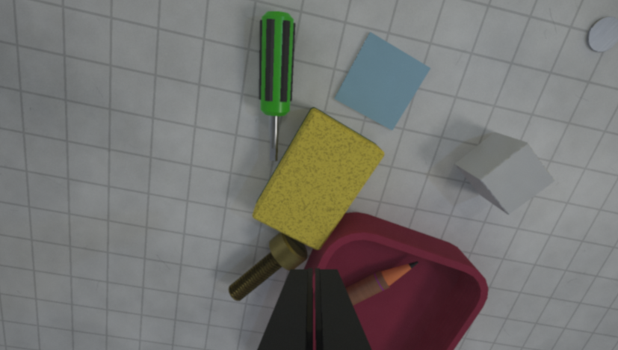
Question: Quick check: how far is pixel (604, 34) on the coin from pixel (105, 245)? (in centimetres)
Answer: It comes to 41.2 cm.

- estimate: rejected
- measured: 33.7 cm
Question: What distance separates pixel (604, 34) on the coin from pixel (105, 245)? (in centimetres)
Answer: From what you told me, 33.7 cm.

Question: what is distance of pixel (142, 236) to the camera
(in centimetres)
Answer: 21.2 cm.

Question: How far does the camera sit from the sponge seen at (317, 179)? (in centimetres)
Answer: That's 17.8 cm.

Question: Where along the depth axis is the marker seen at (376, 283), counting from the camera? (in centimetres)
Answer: It's 21.3 cm away.

